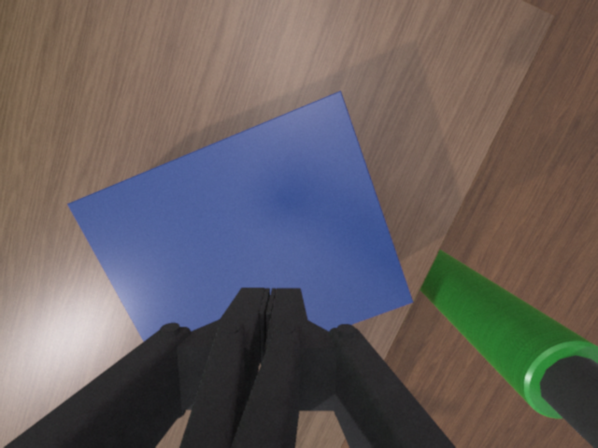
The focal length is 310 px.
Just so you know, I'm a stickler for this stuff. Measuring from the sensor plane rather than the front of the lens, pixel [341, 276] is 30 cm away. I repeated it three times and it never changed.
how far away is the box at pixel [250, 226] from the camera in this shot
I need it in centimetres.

28.9

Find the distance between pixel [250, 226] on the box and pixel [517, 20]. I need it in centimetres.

37.1

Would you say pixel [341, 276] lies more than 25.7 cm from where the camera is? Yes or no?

Yes

